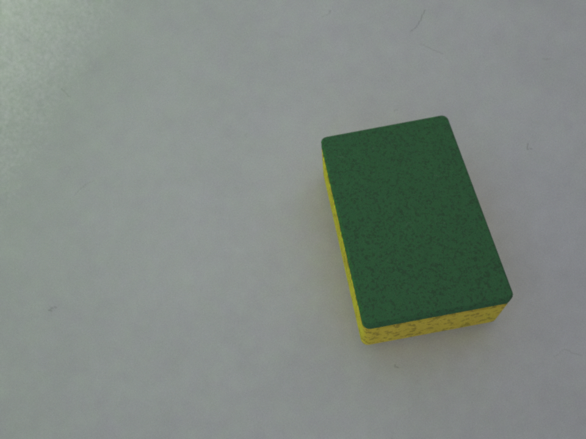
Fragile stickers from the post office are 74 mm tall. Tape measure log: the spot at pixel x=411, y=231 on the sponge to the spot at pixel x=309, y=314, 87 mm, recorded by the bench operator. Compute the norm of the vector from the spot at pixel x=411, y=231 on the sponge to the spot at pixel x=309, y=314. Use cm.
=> 8.7 cm
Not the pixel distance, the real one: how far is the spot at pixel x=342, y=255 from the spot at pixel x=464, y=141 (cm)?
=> Approximately 13.4 cm
